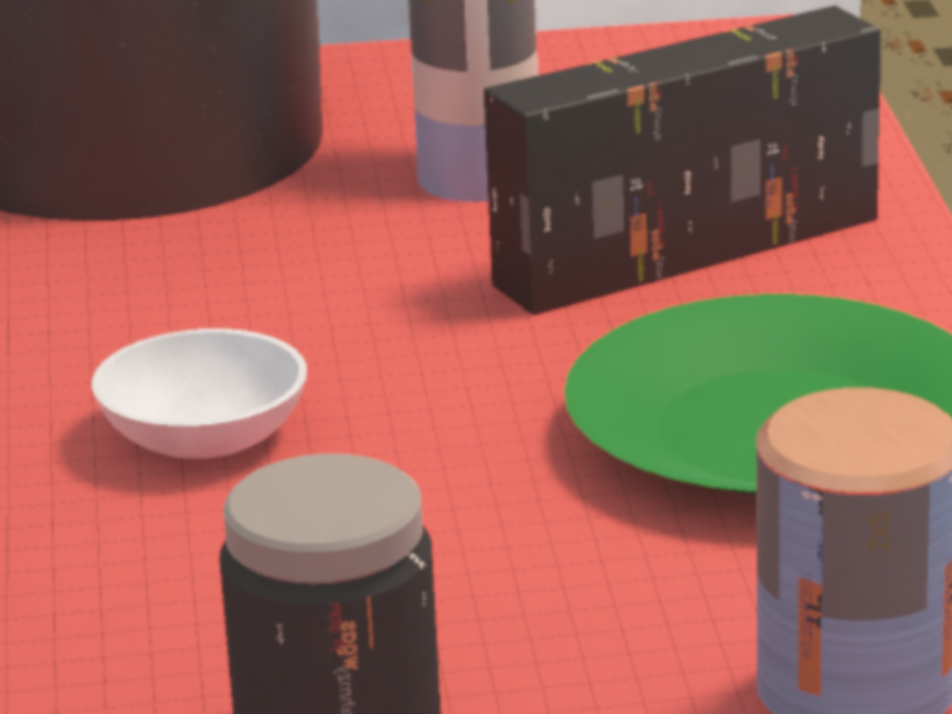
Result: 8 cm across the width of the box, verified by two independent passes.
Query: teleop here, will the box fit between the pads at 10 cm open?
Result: Yes.
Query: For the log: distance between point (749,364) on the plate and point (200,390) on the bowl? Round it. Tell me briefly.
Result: I get 18 cm.
